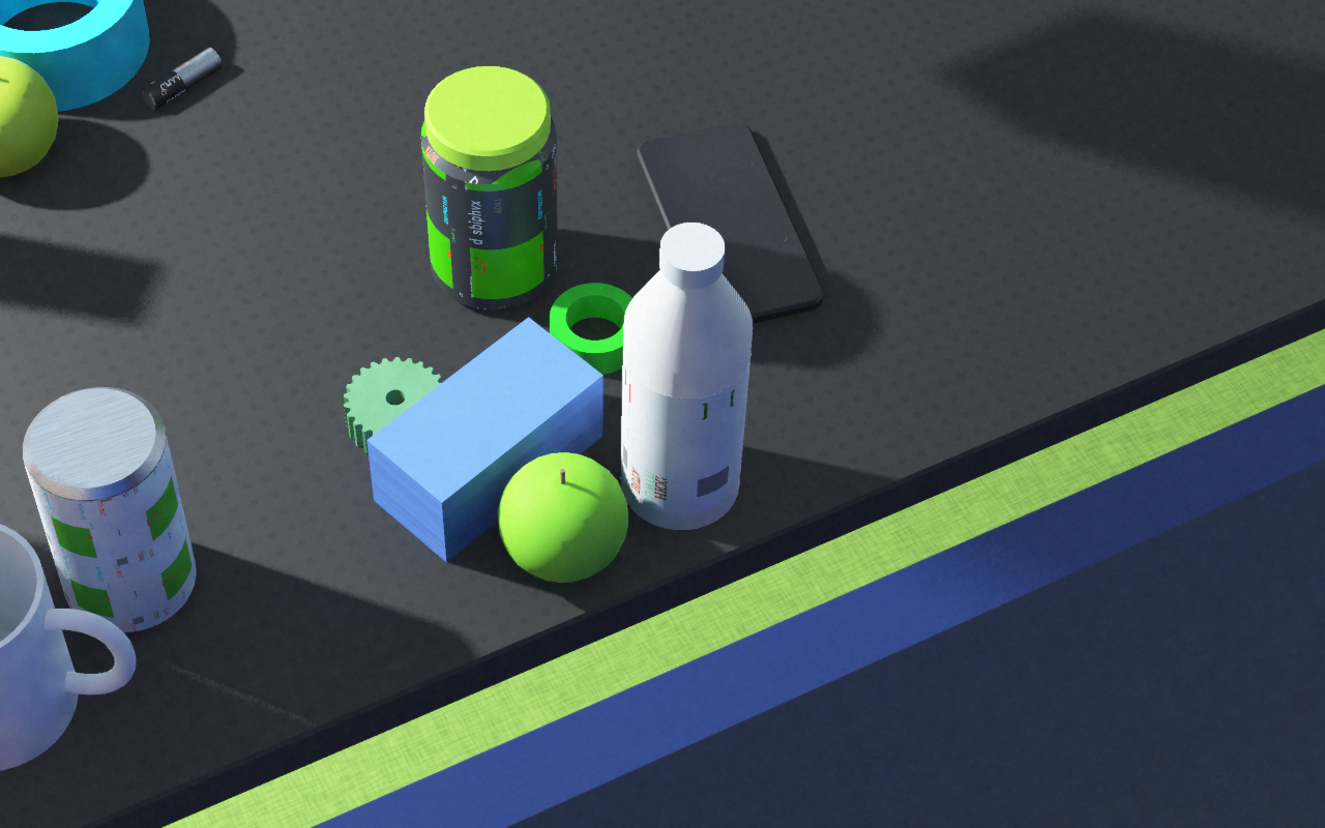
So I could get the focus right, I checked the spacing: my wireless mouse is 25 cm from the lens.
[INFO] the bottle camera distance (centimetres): 116.6
